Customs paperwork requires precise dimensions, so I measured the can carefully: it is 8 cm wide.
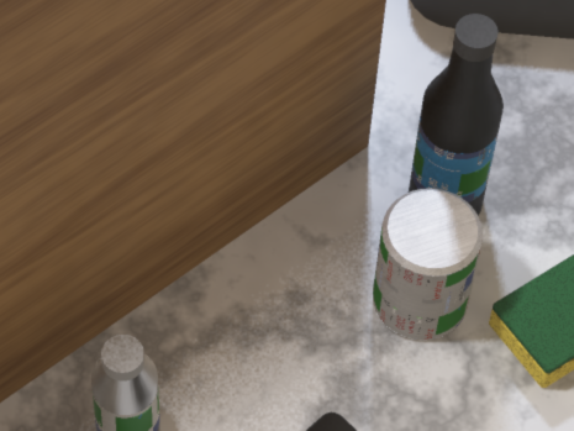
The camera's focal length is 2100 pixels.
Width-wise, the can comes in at 8 cm.
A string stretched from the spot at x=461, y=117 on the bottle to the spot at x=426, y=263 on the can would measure 12 cm.
